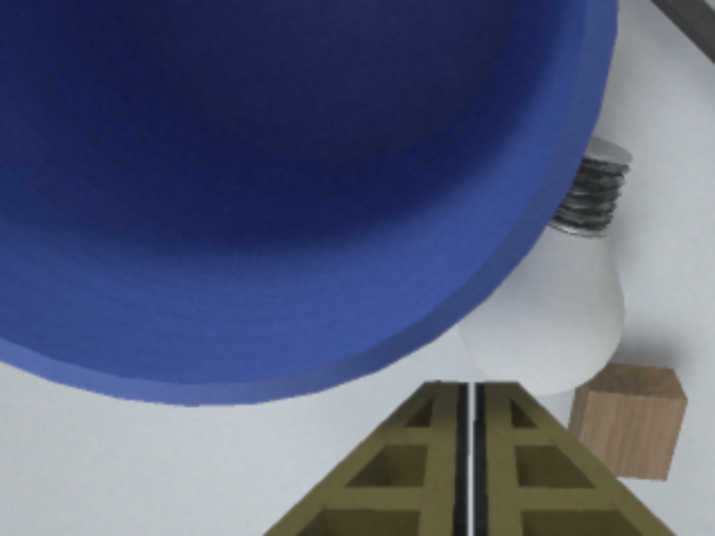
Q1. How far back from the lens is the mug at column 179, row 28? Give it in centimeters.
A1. 16 cm

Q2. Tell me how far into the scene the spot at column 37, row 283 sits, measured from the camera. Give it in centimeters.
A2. 9.7 cm

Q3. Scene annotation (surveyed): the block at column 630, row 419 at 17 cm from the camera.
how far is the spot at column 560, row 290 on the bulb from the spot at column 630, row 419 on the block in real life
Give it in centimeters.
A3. 5.2 cm

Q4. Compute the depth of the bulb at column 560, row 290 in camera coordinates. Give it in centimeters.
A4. 13.9 cm

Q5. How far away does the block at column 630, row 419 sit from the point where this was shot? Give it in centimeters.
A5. 17 cm

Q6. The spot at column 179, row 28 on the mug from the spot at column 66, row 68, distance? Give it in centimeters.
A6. 3.4 cm

